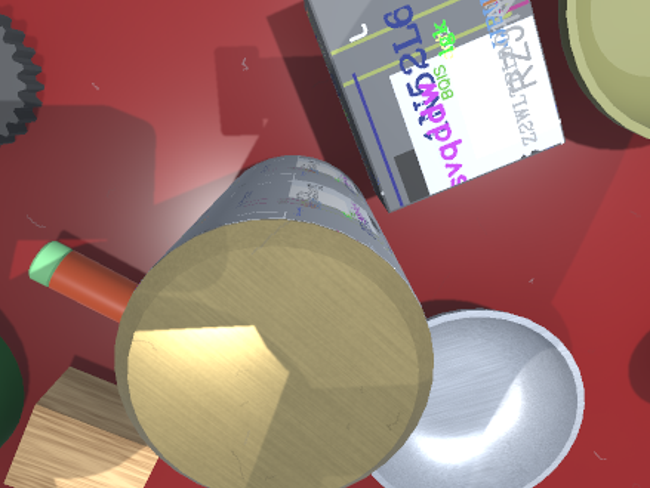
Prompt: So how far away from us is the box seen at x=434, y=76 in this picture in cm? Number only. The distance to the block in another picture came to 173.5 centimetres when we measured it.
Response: 16.1

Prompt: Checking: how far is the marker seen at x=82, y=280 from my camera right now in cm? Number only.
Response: 20.3

